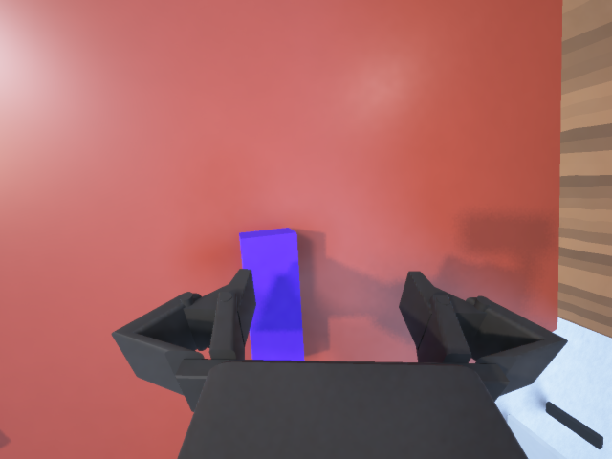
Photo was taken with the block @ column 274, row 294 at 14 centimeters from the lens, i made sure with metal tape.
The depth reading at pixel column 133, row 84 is 12 centimeters.
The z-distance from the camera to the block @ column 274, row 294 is 14 centimeters.
